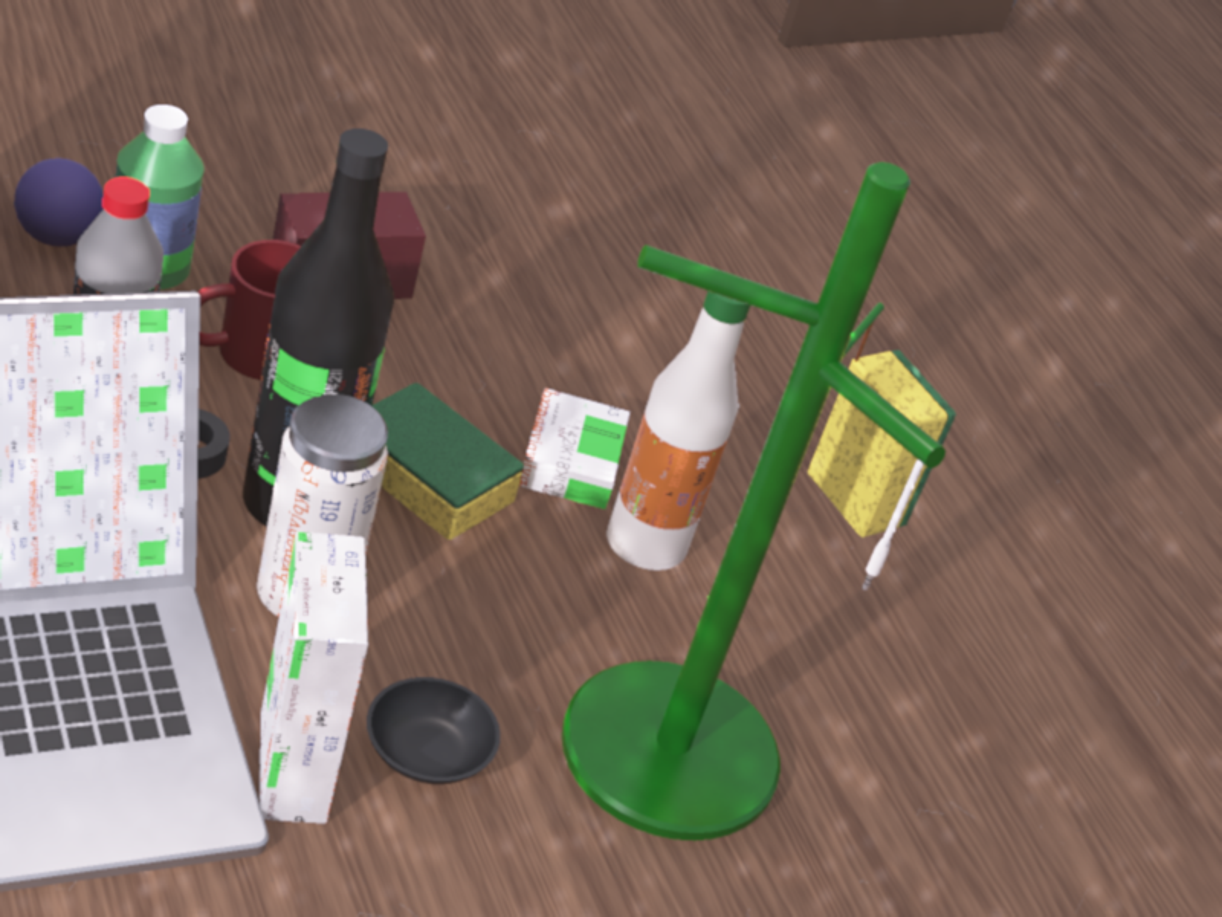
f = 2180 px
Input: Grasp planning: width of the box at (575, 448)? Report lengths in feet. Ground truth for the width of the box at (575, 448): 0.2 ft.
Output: 0.2 ft
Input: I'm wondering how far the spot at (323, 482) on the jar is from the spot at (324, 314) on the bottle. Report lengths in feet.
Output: 0.3 ft
